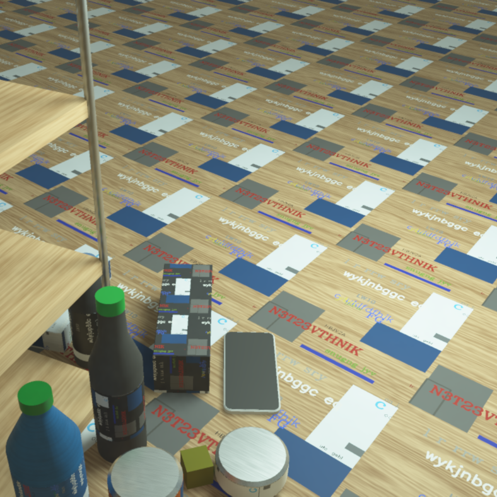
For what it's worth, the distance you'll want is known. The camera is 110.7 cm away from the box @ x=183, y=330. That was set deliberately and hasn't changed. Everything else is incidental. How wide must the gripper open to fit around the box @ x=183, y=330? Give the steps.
Distance ~ 110.7 cm (given)
Edge pixels: (156, 327), (211, 329)
Span in pixels = sqrt((211 - 156)**2 + (329 - 327)**2) = 55 px
Focal length ~ 690 px
True span = distance * span in pixels / focal length = 110.7 * 55 / 690 = 8.8 cm
